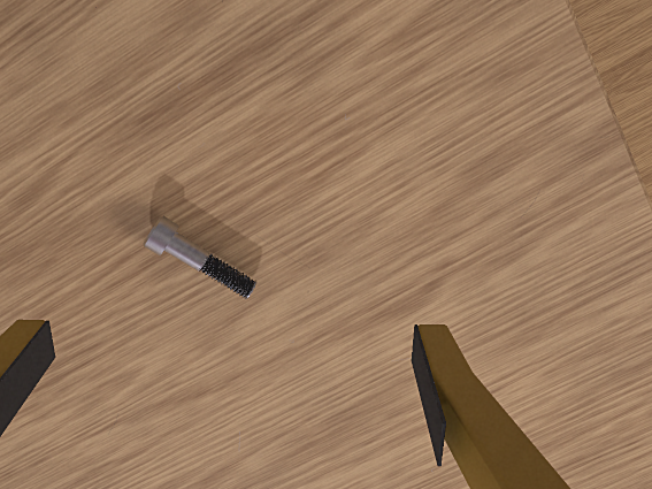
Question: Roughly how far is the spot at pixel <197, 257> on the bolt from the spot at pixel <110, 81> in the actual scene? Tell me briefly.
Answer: About 3.1 inches.

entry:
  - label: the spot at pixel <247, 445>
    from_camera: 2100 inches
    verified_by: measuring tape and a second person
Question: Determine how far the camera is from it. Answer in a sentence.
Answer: It looks closer to 12.5 inches, so I'd double-check that 2100 inches.

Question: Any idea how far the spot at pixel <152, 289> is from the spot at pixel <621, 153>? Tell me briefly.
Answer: Estimated: 8.4 inches.

